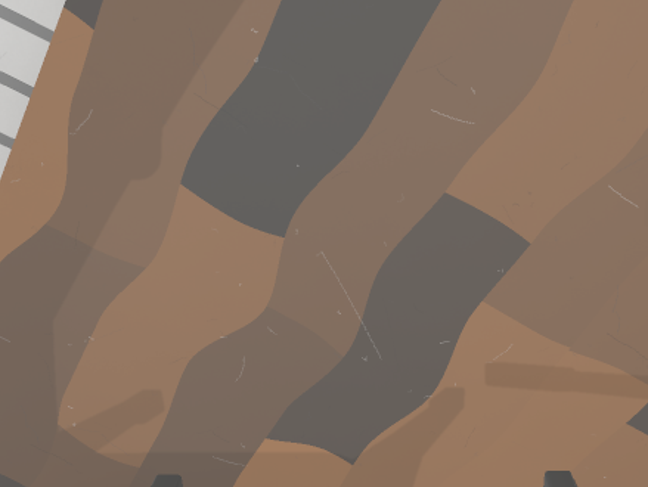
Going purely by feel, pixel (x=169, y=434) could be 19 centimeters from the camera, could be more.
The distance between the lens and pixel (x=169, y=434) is 26 centimeters.
